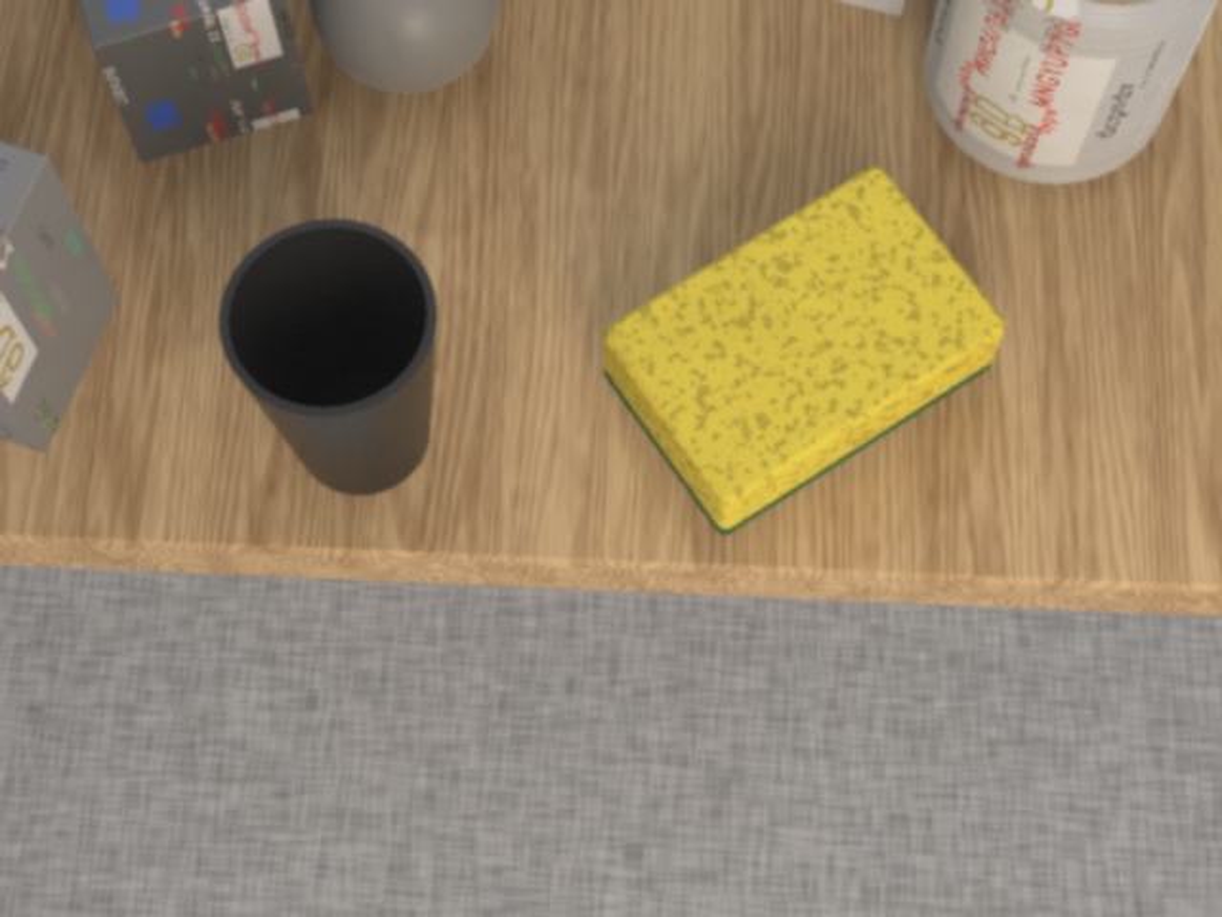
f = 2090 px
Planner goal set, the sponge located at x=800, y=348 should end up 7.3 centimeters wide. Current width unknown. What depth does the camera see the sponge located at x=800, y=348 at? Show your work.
Actual size ~ 8.0 cm
Opposite edges: (740, 246), (867, 446)
Size in the image = sqrt((867 - 740)**2 + (446 - 246)**2) = 237 px
Depth = focal length * actual size / size in the image = 2090 * 8.0 / 237 = 70.5 cm
